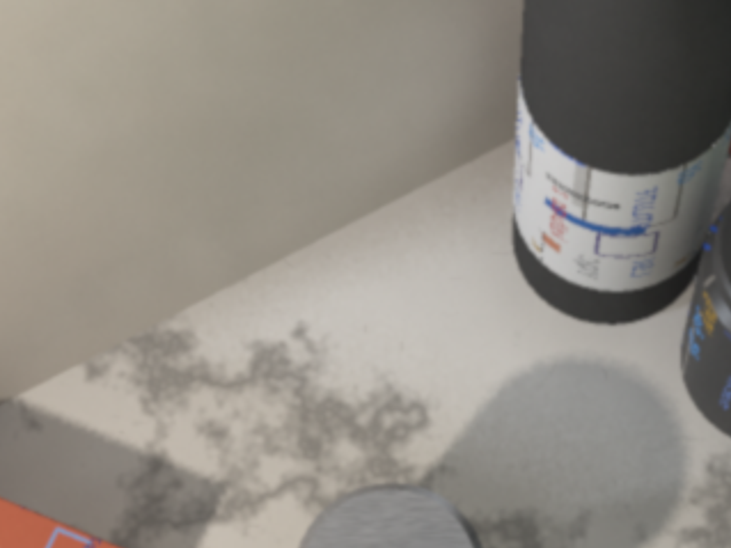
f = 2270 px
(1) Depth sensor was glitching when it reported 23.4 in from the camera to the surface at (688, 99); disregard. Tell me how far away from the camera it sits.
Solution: Approximately 32.3 in.
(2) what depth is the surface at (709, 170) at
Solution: That's 35.4 in.
